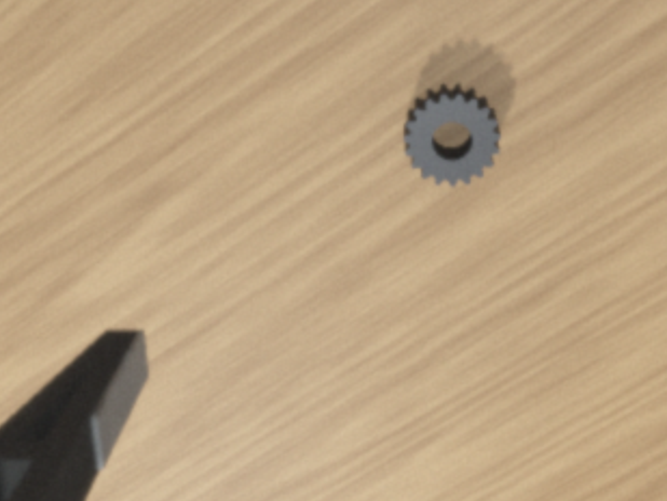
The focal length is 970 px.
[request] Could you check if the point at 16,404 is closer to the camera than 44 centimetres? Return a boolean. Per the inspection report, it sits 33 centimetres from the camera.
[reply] True
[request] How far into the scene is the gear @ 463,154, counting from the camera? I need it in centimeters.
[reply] Approx. 27 centimetres.
